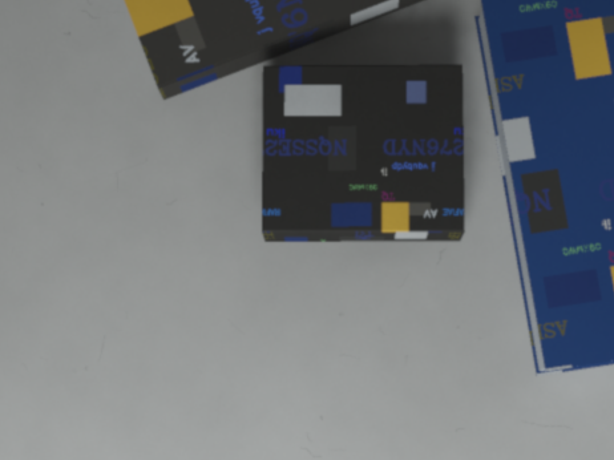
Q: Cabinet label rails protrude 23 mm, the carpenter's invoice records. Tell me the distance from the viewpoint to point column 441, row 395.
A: Approx. 693 mm.
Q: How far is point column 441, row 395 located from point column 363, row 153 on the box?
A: Approx. 115 mm.
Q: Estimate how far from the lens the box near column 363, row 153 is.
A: Approx. 682 mm.
